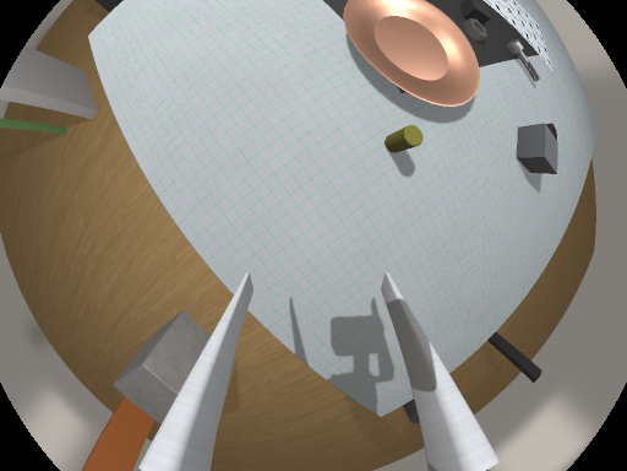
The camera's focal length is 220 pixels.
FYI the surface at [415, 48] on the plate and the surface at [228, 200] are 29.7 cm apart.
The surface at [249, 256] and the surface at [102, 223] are 178.5 cm apart.
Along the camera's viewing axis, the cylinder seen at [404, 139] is 16.6 cm out.
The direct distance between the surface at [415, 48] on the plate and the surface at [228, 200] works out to 29.7 cm.
